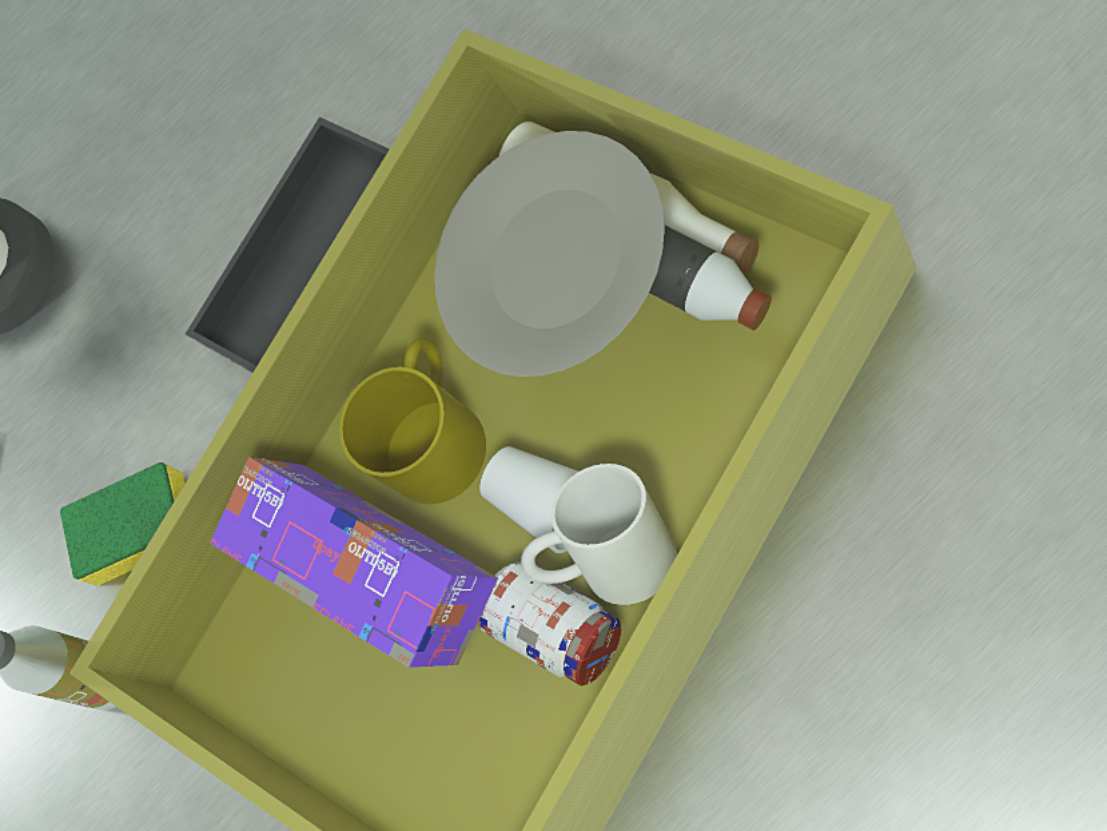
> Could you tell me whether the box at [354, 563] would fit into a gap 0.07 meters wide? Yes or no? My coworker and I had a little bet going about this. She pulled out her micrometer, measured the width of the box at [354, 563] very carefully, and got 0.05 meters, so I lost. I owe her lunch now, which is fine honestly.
yes
